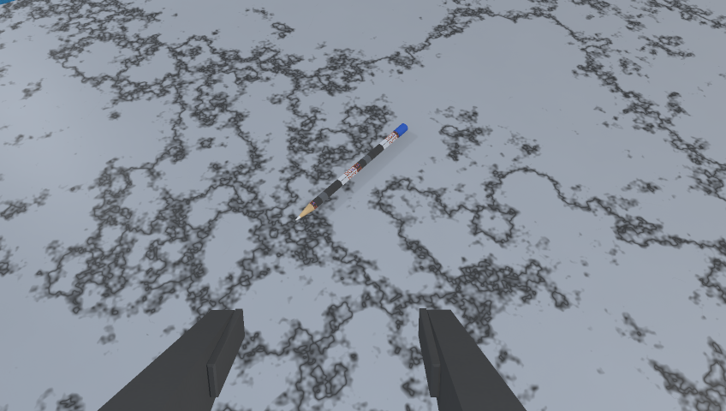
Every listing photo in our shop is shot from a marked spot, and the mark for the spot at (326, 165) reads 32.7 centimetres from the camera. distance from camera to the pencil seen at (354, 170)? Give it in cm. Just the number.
31.7
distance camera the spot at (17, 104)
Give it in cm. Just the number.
35.8
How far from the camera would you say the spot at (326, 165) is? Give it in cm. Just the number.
32.7
